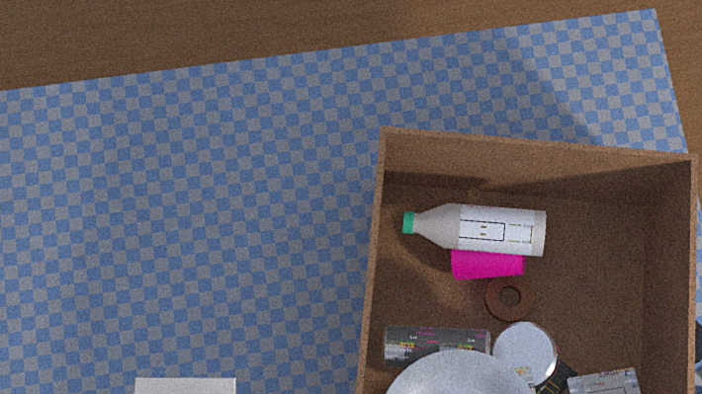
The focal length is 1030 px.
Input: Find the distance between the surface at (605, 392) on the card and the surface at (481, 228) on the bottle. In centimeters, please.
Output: 26 cm
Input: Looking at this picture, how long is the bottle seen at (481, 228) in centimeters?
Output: 19 cm
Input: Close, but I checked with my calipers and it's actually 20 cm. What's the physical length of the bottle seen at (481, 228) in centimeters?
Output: 20 cm
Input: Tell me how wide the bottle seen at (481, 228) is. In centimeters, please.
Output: 6 cm
